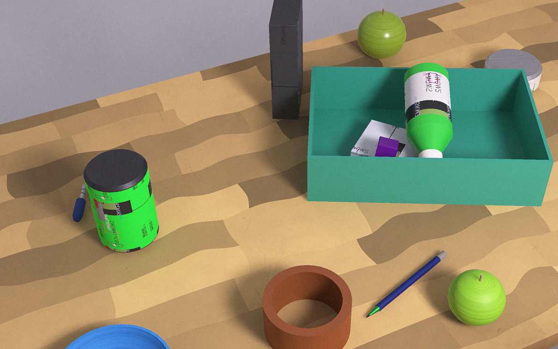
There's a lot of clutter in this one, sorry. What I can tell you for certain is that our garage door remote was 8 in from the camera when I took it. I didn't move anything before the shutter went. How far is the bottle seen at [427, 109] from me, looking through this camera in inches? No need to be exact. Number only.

39

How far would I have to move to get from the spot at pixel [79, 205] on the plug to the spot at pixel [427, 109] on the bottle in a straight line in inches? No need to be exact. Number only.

18

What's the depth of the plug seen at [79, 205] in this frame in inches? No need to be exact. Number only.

39

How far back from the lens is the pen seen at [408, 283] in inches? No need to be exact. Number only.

35

